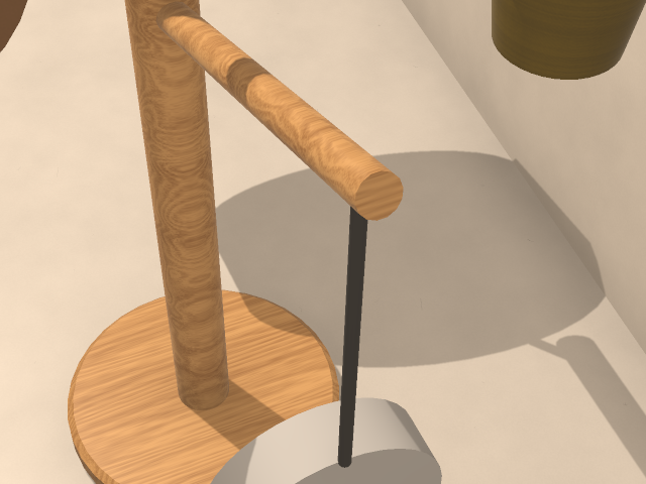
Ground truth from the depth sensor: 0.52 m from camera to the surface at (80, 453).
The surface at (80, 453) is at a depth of 0.52 m.
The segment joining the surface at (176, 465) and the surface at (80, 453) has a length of 0.046 m.
